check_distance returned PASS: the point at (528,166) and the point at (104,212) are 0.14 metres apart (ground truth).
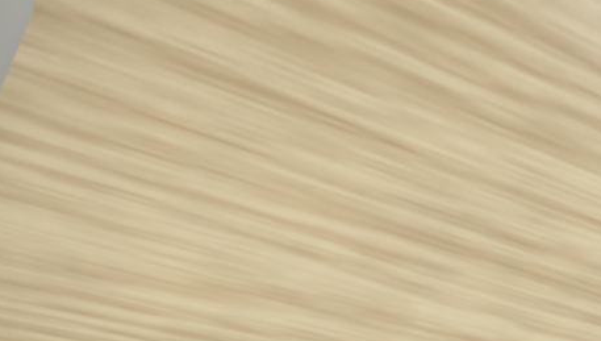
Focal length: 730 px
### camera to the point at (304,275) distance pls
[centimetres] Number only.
26.8

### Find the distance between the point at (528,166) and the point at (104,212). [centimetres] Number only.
14

